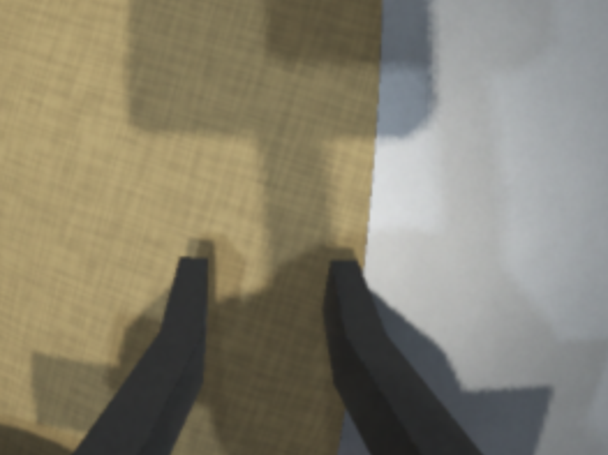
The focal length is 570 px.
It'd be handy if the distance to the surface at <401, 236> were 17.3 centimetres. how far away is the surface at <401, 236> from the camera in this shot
roughly 14.2 centimetres
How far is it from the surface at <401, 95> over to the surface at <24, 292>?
roughly 11.5 centimetres
